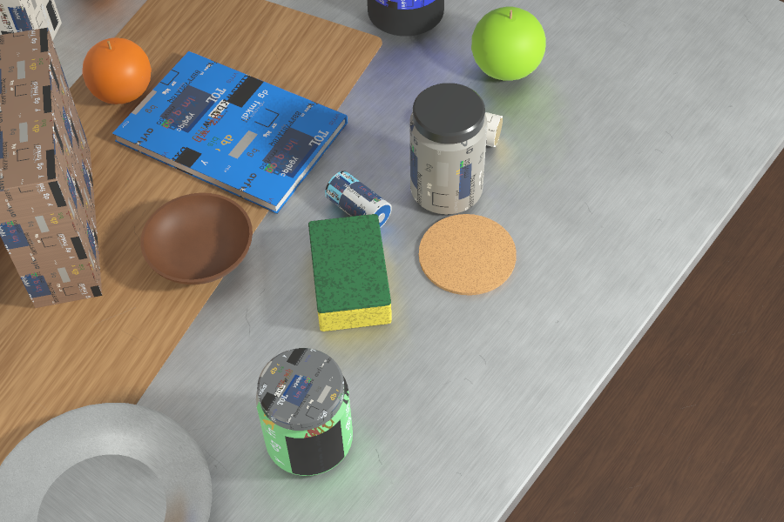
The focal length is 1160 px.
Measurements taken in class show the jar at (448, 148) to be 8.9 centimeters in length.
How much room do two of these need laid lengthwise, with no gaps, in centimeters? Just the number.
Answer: 17.8
